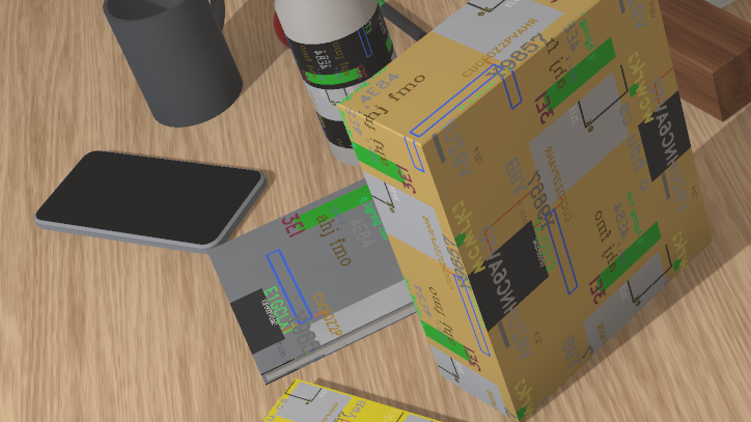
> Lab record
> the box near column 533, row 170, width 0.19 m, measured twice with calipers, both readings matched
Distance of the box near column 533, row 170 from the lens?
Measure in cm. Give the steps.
Physical size = 19.0 cm (as stated)
Endpoints: (405, 281), (673, 73)
Apparent size = √((673 - 405)² + (281 - 73)²) = 339 px
Focal length ≈ 1700 px
Distance = focal length × physical size / apparent size = 1700 × 19.0 / 339 = 95.3 cm
